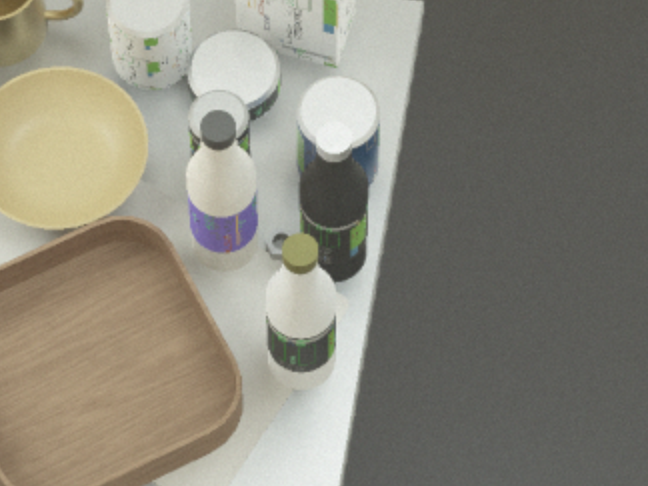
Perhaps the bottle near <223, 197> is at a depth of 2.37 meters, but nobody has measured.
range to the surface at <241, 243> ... 3.03 meters
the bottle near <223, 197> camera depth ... 2.94 meters
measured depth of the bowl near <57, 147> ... 3.12 meters
